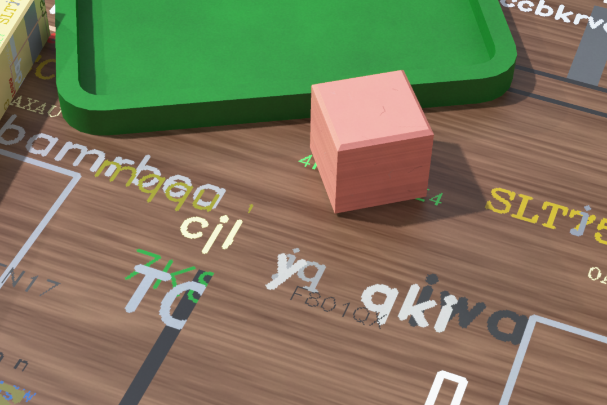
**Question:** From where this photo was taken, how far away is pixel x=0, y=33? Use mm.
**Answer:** Around 408 mm.

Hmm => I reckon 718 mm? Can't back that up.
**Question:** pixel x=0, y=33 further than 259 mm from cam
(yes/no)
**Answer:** Yes.

